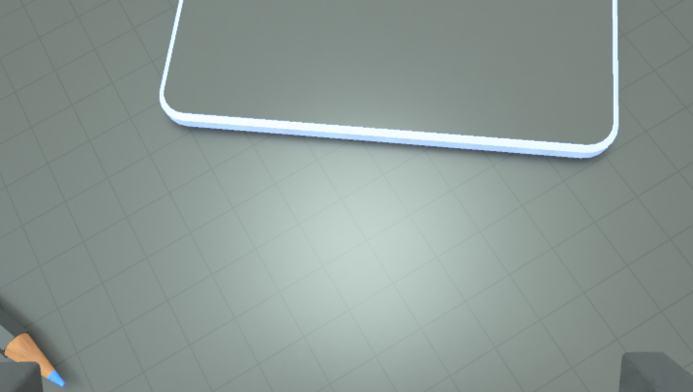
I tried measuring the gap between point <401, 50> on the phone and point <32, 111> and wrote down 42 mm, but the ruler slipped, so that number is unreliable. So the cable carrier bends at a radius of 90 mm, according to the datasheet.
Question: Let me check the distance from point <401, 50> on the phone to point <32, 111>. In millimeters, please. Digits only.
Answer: 134

